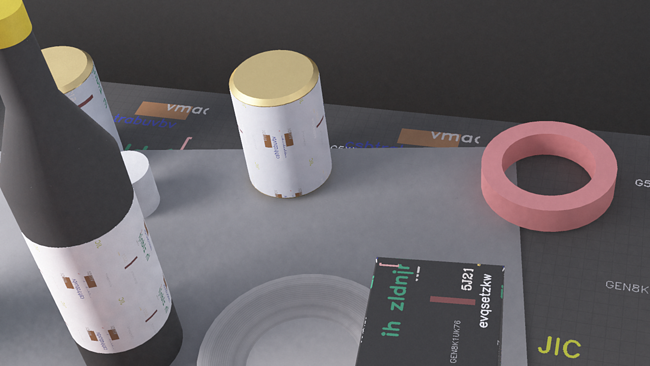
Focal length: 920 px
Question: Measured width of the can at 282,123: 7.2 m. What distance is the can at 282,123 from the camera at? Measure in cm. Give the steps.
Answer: 7.2 m can't be right, so I'll go by the picture.
Real size ≈ 7.2 cm
Opposite edges: (239, 132), (324, 115)
Size in pixels = sqrt((324 - 239)^2 + (132 - 115)^2) = 87 px
Distance from the camera = focal length * real size / size in pixels = 920 * 7.2 / 87 = 76.1 cm
